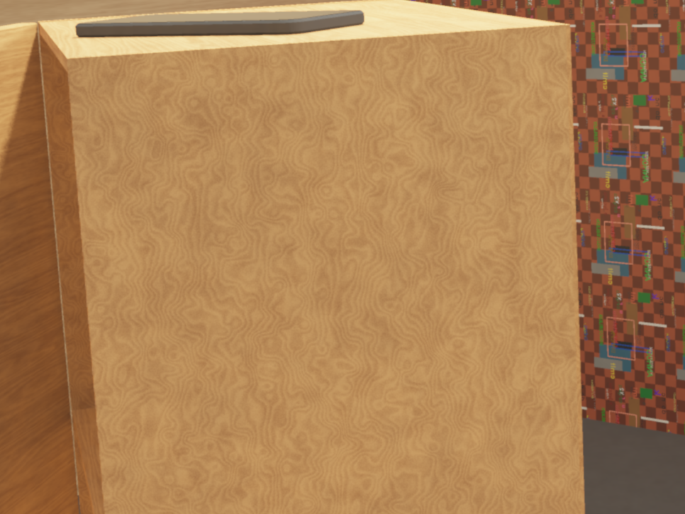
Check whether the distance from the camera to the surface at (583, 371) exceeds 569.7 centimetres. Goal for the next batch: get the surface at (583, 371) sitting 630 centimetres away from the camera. No.
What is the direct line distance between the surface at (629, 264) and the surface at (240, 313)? About 370.7 centimetres.
